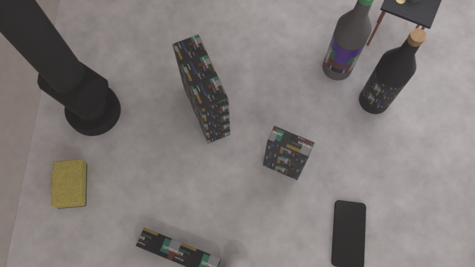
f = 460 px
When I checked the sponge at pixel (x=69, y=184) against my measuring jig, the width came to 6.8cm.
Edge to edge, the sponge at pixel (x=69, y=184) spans 6.8cm.
